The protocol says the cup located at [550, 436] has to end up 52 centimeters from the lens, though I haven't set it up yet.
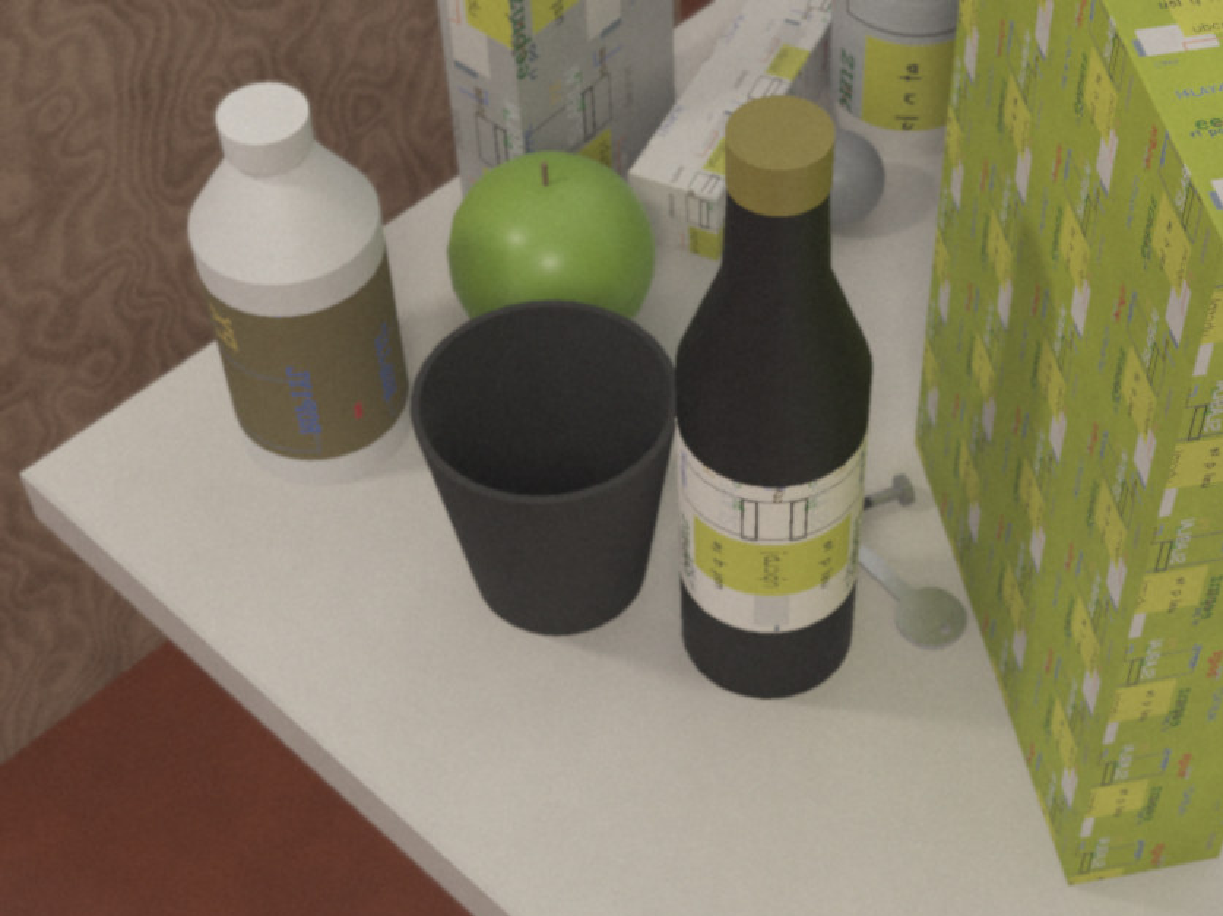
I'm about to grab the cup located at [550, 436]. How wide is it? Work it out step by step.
Distance from the camera ≈ 71.4 cm
Endpoints: (428, 467), (667, 467)
Size in the image = 667 - 428 = 239 px
Focal length ≈ 2220 px
Actual size = distance from the camera * size in the image / focal length = 71.4 * 239 / 2220 = 7.7 cm
